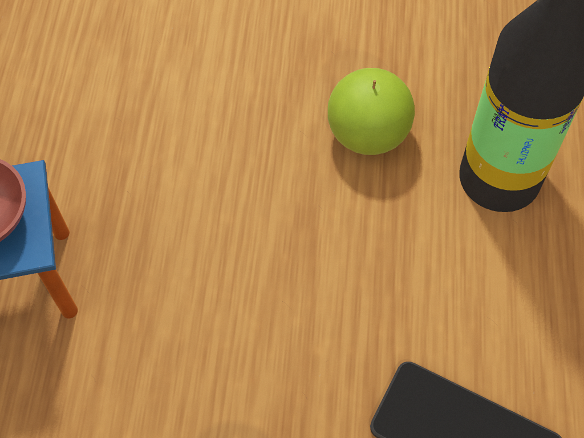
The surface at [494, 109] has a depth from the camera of 72.9 cm.
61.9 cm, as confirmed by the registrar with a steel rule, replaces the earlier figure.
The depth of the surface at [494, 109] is 61.9 cm.
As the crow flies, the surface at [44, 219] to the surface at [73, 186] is 12.1 cm.
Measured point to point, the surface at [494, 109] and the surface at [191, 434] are 30.2 cm apart.
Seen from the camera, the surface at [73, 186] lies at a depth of 72.6 cm.
